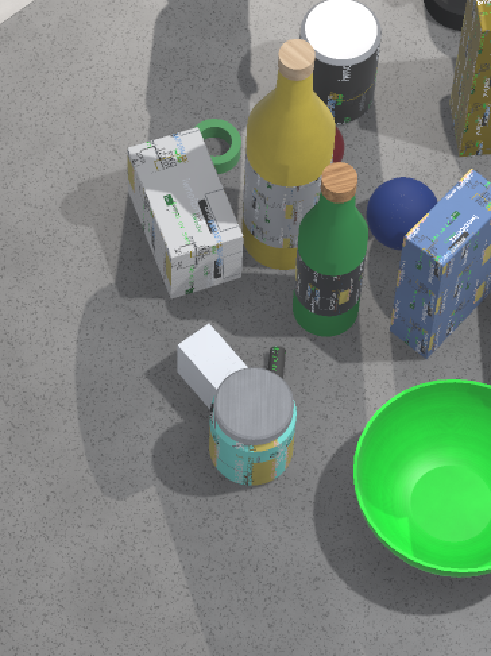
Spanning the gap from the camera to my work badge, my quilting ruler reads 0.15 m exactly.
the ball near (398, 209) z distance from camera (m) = 2.49
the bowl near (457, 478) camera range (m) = 2.44
